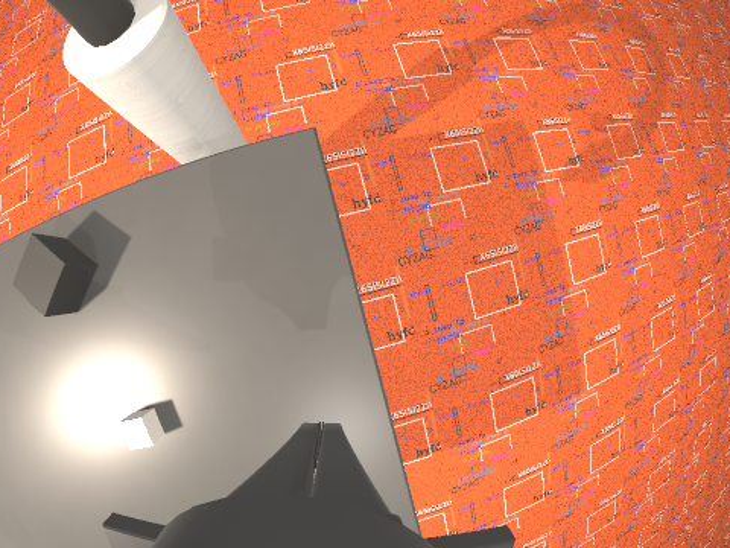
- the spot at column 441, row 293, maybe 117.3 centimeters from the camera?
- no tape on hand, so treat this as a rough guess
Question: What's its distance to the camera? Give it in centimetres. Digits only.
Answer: 102.5

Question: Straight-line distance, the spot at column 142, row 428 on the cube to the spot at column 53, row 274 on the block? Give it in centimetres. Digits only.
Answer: 10.3

